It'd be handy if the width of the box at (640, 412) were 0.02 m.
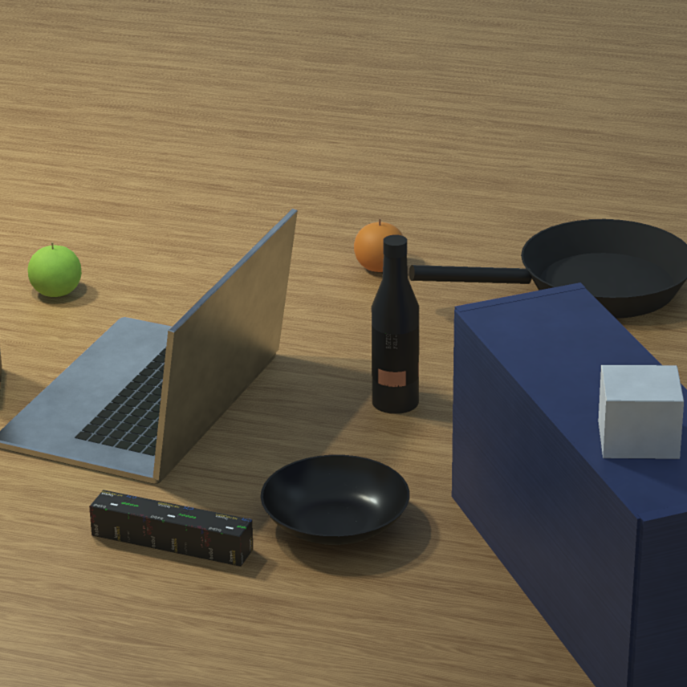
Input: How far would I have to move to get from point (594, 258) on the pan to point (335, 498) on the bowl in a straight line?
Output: 0.72 m
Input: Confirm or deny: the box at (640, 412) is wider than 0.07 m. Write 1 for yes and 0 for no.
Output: 1
